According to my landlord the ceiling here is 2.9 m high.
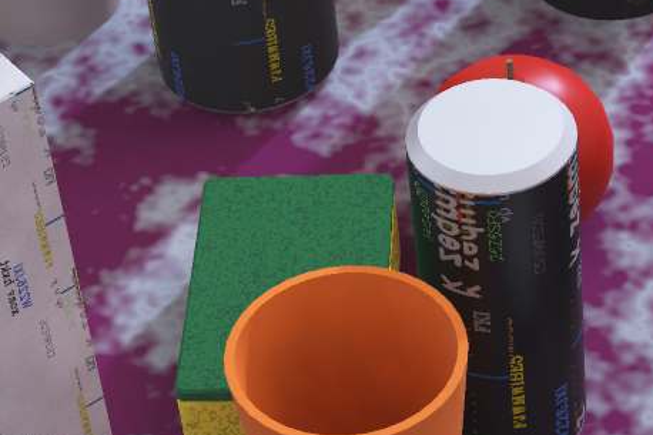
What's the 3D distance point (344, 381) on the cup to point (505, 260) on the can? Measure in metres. 0.066 m
